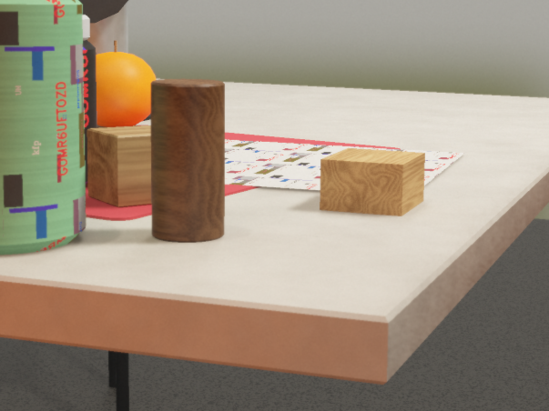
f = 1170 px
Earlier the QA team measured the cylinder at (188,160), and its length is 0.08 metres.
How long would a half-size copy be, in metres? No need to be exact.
0.04 metres.
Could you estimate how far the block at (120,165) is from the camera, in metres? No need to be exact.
0.65 metres.
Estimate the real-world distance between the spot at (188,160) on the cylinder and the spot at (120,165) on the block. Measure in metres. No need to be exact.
0.1 metres.
